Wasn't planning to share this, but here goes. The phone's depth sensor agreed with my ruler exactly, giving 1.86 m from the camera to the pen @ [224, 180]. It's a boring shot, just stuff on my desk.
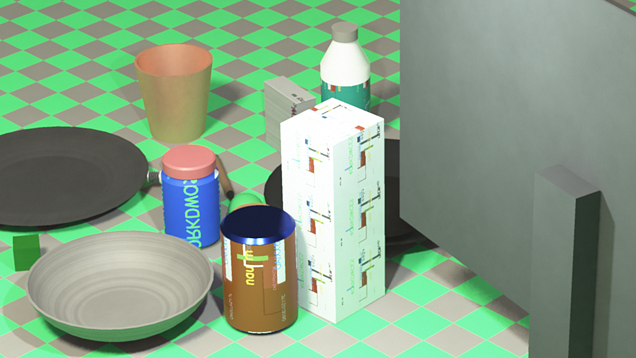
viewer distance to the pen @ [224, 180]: 1.86 m.
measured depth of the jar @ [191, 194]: 1.74 m.
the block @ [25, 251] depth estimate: 1.73 m.
